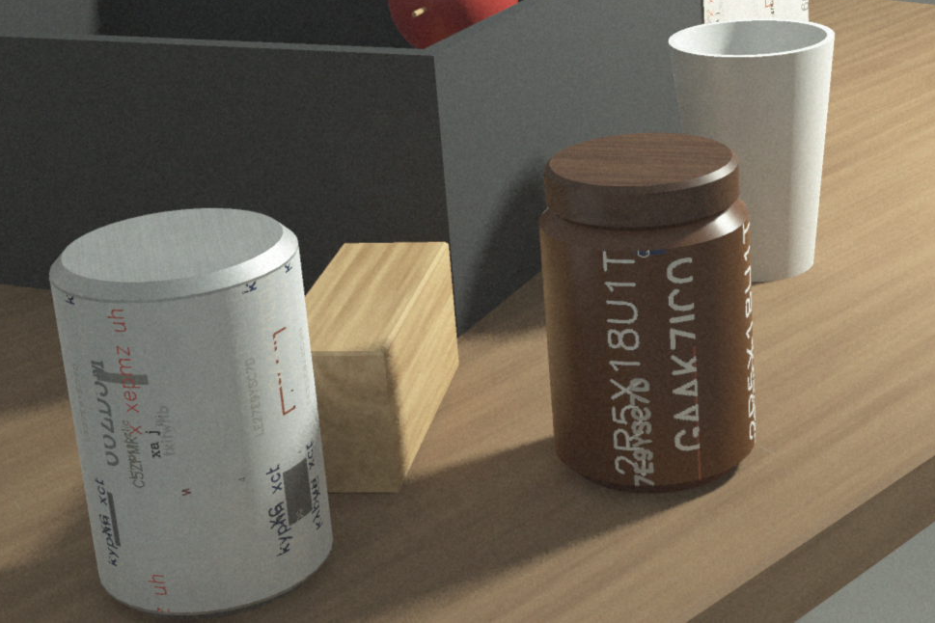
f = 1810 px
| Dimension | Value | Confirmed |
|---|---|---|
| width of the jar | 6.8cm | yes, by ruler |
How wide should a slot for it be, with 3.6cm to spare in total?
That comes to 10.4cm.
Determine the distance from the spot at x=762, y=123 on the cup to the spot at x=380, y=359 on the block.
It comes to 22.9cm.
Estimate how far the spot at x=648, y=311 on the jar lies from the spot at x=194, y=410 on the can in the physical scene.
It comes to 14.7cm.
